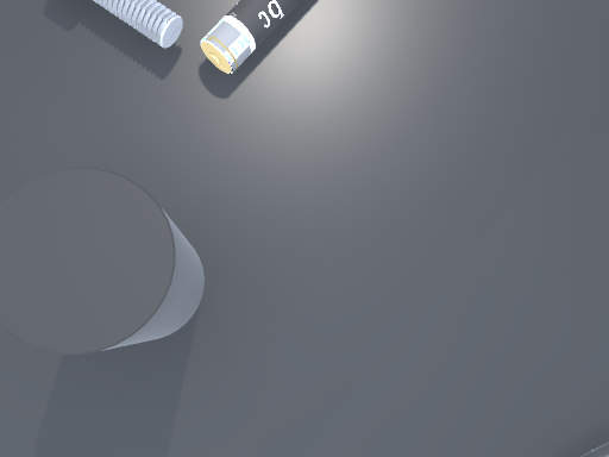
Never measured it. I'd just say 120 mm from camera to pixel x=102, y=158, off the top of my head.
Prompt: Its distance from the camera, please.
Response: Approx. 167 mm.

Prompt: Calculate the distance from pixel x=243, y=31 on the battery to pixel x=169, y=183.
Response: Approx. 55 mm.

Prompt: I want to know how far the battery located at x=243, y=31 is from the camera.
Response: Approx. 165 mm.

